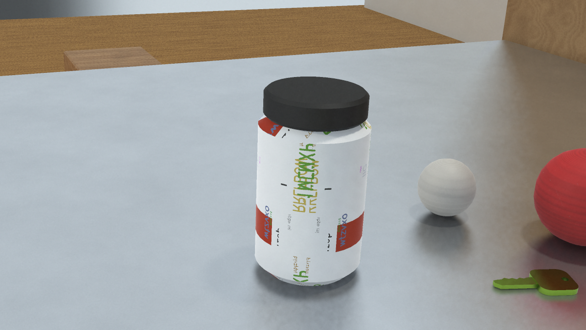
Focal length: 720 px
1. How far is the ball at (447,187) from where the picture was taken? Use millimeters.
477 mm
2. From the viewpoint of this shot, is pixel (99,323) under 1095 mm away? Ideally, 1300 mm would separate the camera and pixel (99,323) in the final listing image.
yep
